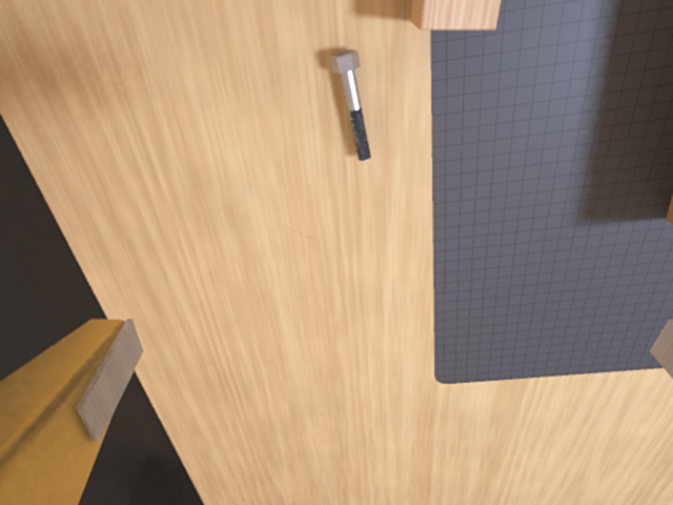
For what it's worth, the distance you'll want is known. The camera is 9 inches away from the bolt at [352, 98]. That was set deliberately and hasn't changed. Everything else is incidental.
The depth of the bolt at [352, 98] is 9 inches.
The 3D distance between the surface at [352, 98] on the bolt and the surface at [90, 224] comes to 8 inches.
